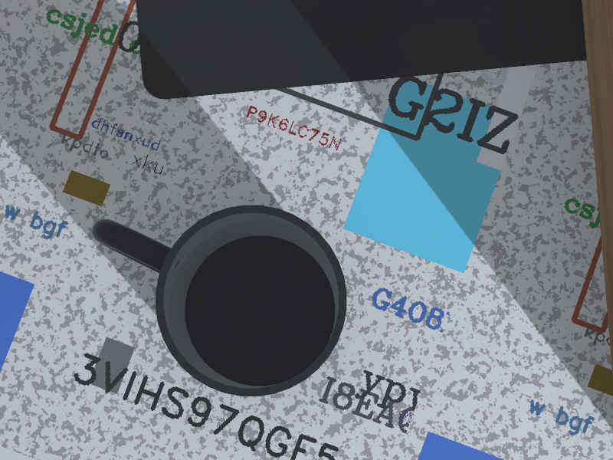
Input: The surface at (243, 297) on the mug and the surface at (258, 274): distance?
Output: 1.2cm.
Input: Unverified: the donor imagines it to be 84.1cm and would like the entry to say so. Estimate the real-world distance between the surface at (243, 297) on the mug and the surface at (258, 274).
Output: 1.2cm.
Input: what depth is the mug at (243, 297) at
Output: 61.6cm.
